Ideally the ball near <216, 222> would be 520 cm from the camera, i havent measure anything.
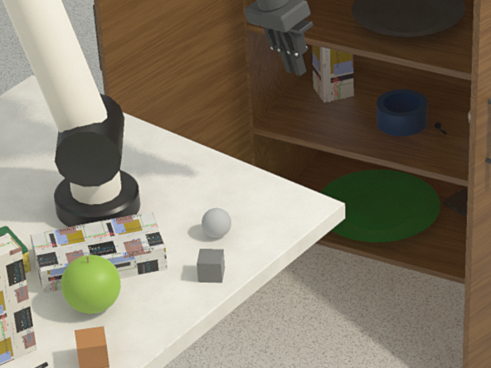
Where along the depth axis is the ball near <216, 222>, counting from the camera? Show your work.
True span ~ 4.1 cm
Endpoints: (201, 222), (230, 222)
Apparent span = 230 - 201 = 29 px
Focal length ~ 1820 px
Depth = focal length * true span / apparent span = 1820 * 4.1 / 29 = 257.3 cm
